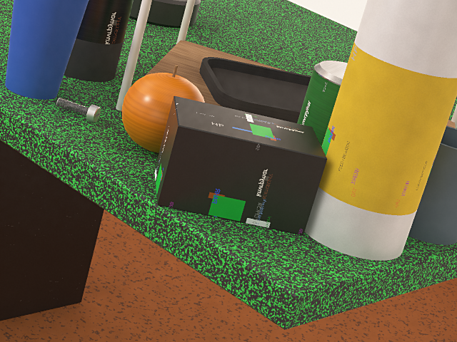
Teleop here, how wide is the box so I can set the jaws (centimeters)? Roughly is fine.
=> 13 cm
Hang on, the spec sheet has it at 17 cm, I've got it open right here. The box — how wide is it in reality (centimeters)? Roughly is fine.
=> 17 cm
